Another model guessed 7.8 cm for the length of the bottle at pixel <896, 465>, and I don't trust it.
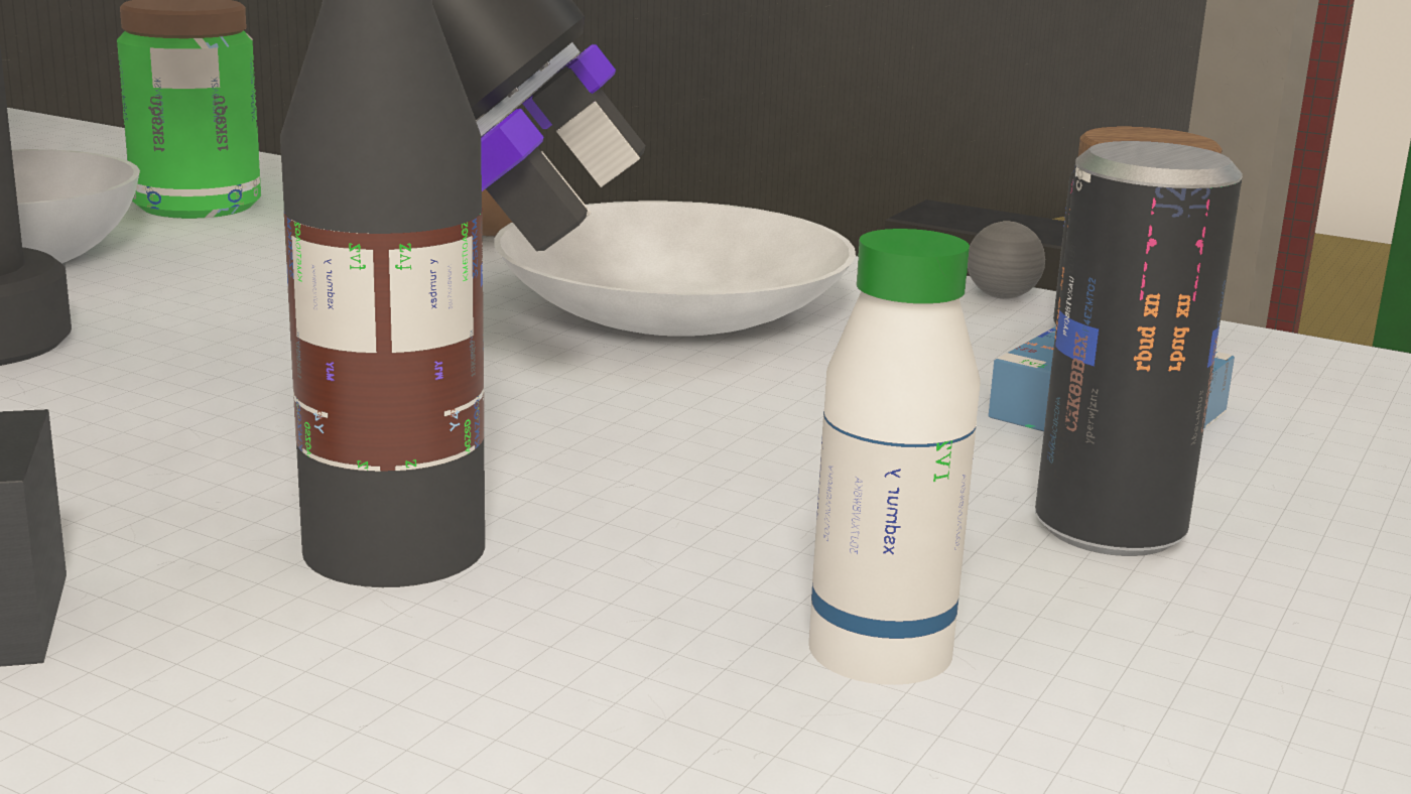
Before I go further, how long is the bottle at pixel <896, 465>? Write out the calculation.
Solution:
Depth ≈ 46.1 cm
Edge pixels: (875, 683), (916, 230)
Size in pixels = sqrt((916 - 875)^2 + (683 - 230)^2) = 455 px
Focal length ≈ 1630 px
Real size = depth * size in pixels / focal length = 46.1 * 455 / 1630 = 12.9 cm
